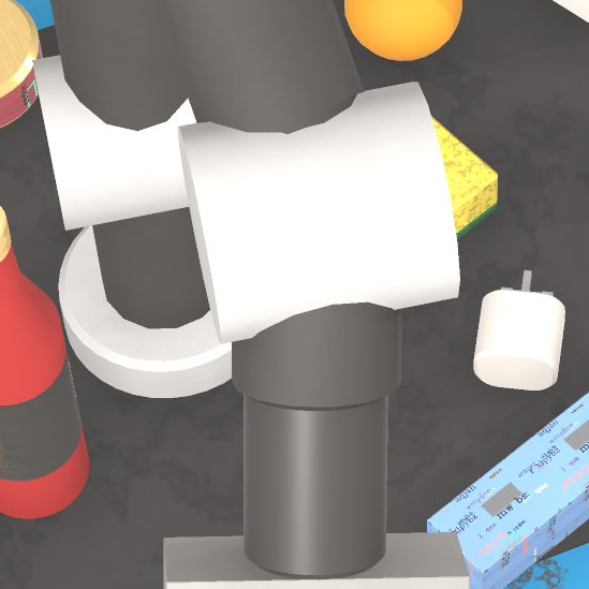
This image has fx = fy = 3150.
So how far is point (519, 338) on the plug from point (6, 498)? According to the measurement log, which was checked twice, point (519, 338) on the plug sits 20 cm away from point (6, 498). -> 20 cm
